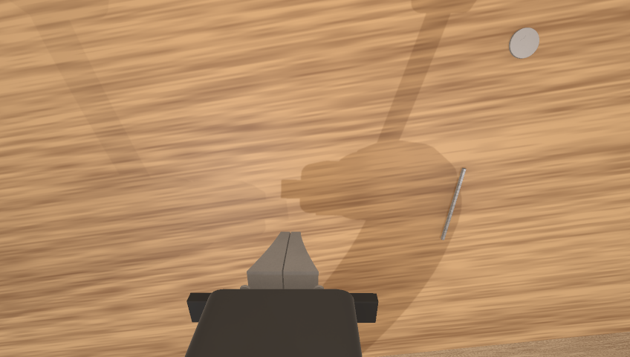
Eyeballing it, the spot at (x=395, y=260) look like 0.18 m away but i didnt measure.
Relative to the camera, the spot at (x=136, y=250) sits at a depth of 0.26 m.
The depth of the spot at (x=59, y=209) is 0.25 m.
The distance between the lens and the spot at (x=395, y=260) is 0.26 m.
